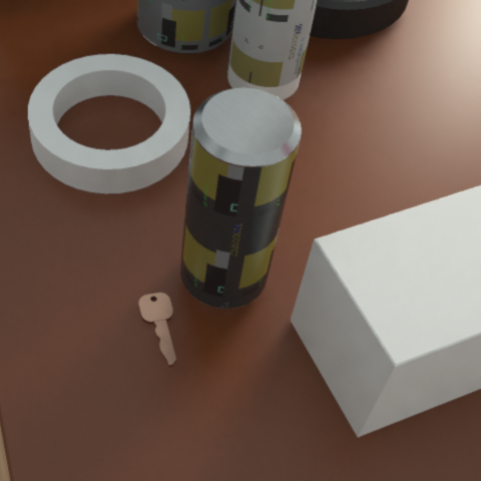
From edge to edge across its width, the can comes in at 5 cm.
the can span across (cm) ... 5
